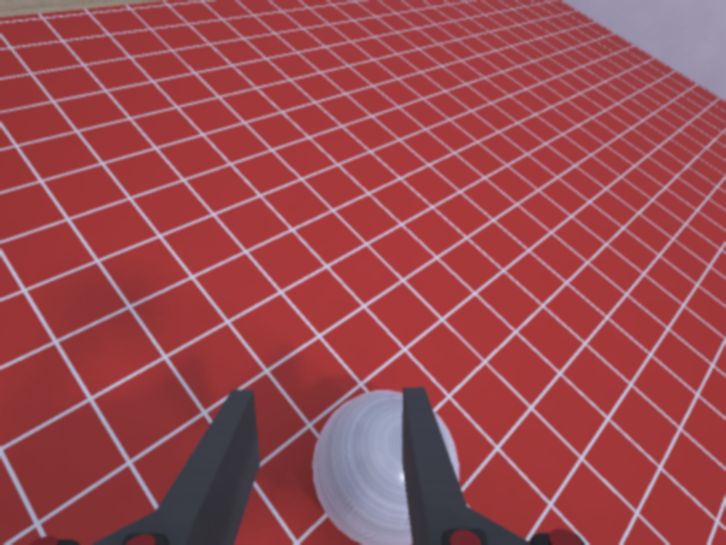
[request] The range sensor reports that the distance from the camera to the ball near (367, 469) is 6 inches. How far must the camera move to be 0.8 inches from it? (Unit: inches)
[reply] 5.2
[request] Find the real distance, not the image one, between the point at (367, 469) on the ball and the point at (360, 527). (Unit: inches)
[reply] 0.8
